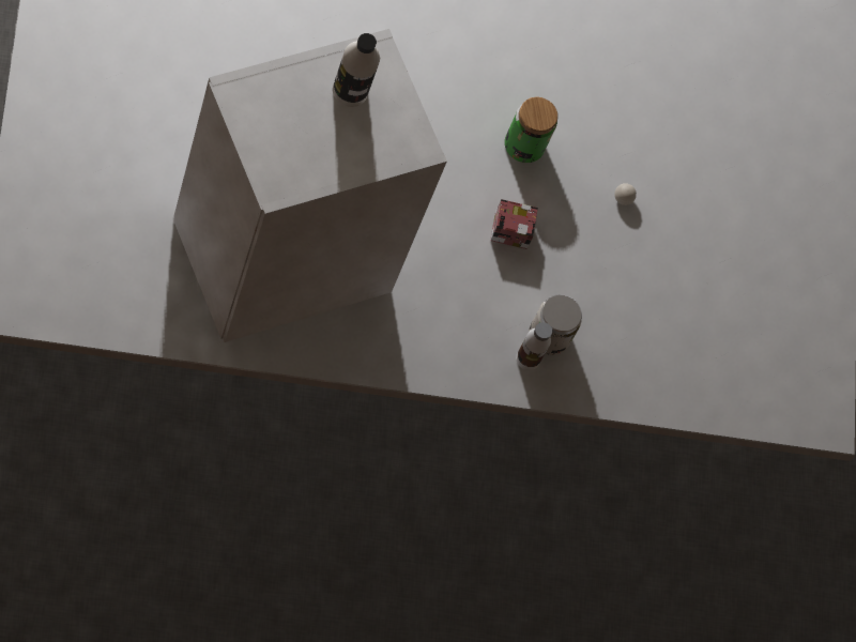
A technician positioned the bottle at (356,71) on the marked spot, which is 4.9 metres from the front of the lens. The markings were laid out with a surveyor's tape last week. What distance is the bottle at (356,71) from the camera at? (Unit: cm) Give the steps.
Depth ≈ 490.0 cm (as stated)
Answer: 490.0 cm
